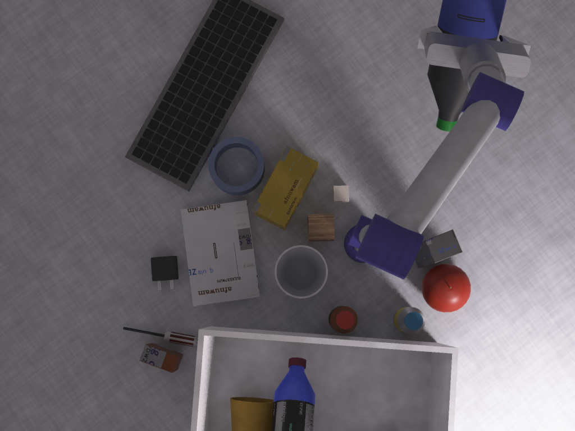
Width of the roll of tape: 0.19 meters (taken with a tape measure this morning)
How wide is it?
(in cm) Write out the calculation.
Real size = 19.0 cm (your figure)
There's nothing to calculate: the width is 19.0 cm.
